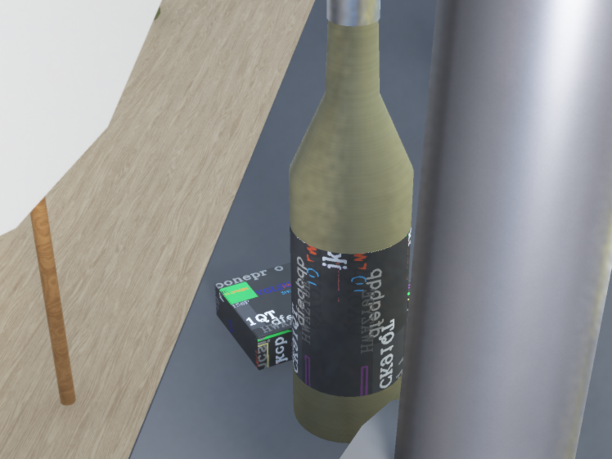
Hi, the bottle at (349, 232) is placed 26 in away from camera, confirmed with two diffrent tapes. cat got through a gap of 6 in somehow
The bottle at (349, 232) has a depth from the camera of 26 in.
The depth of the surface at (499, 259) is 16 in.
